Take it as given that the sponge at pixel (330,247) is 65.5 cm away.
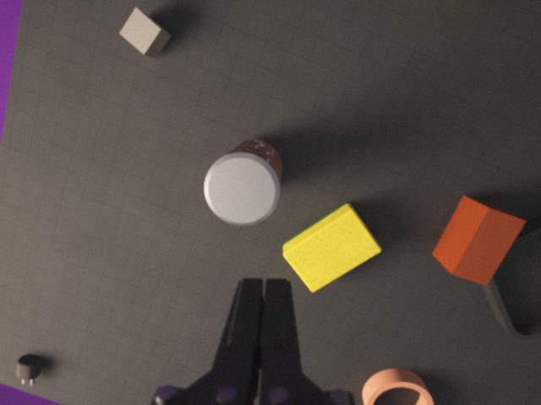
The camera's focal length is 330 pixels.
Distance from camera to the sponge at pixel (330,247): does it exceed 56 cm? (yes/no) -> Yes.
